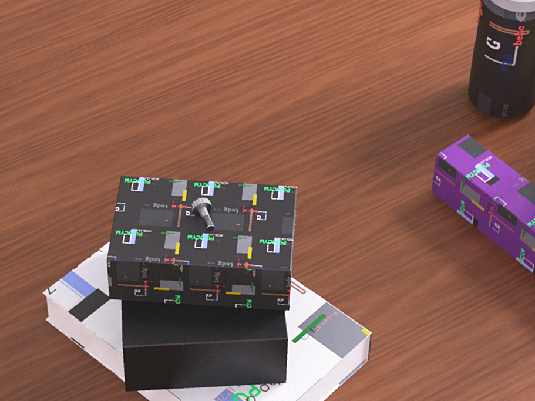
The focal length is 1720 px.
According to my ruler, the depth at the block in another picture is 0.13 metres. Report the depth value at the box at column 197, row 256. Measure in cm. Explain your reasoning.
Real span ≈ 13.0 cm
Opposite edges: (110, 237), (293, 248)
Apparent span = √((293 - 110)² + (248 - 237)²) = 183 px
Distance from the camera = focal length · real span / apparent span = 1720 · 13.0 / 183 = 122.2 cm
